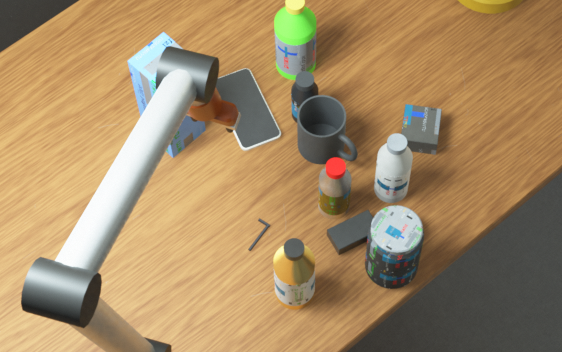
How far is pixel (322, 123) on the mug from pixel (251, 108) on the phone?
0.4 ft
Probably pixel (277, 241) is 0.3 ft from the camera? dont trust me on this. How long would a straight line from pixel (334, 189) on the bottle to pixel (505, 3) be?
1.6 ft
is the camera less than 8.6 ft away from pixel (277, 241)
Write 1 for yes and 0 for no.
1
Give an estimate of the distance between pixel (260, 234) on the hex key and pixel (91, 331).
1.9 ft
